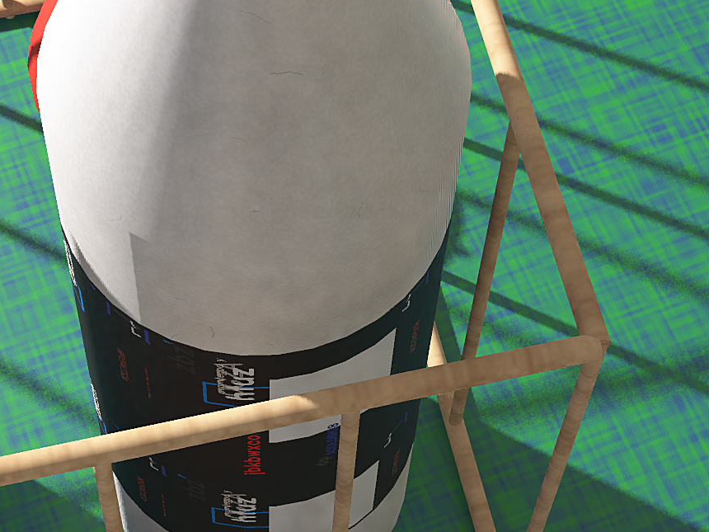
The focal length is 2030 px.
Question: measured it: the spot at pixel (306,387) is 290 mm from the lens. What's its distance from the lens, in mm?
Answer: 290 mm

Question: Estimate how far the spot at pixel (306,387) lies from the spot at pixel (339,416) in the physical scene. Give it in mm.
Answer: 16 mm

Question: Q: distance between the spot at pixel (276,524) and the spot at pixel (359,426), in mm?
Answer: 34 mm

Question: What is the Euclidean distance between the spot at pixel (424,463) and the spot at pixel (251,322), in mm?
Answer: 131 mm

